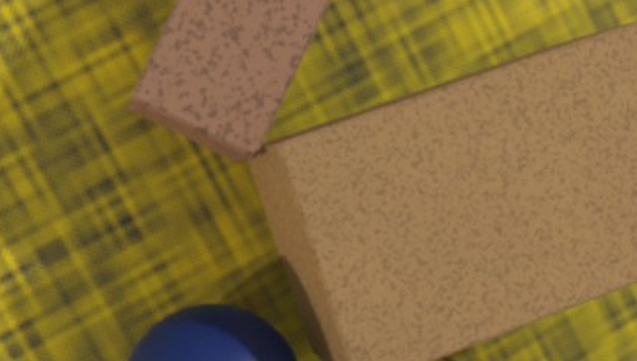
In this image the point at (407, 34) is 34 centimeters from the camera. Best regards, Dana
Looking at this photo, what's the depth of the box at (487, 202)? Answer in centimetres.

approximately 28 centimeters

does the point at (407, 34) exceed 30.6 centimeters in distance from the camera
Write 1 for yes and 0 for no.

1

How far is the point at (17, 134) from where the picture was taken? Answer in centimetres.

approximately 31.7 centimeters

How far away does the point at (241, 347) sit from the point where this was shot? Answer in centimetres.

approximately 28.5 centimeters

